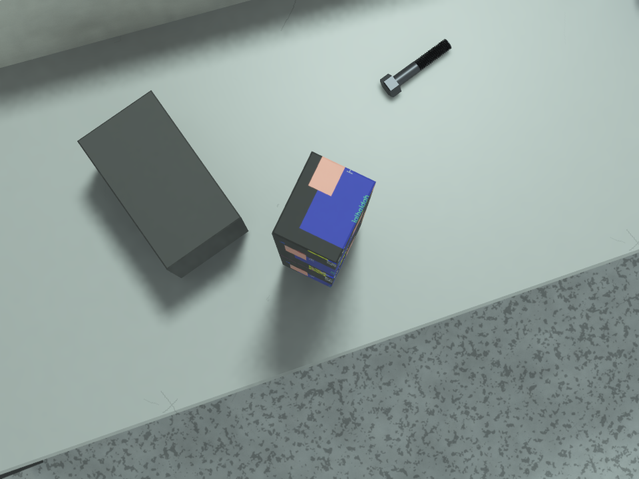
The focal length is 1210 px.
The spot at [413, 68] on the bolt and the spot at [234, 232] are 6.2 inches apart.
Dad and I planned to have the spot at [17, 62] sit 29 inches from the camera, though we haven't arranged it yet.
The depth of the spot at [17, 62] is 30.5 inches.
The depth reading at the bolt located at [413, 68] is 30.2 inches.
